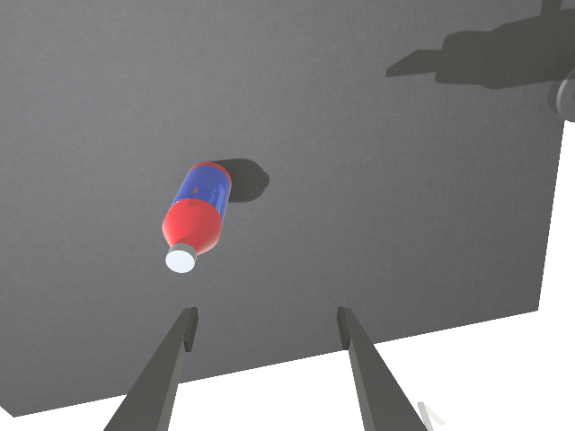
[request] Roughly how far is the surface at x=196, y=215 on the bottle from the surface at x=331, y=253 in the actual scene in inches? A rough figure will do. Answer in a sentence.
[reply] Measured point to point, the surface at x=196, y=215 on the bottle and the surface at x=331, y=253 are 11 inches apart.
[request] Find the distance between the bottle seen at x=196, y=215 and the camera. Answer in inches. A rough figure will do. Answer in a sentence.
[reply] The z-distance from the camera to the bottle seen at x=196, y=215 is 16 inches.
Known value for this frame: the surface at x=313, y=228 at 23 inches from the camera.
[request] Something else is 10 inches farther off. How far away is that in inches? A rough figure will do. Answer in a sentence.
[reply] It works out to 33 inches.
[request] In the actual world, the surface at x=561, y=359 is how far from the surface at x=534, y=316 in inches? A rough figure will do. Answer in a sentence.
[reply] A string stretched from the surface at x=561, y=359 to the surface at x=534, y=316 would measure 19 inches.
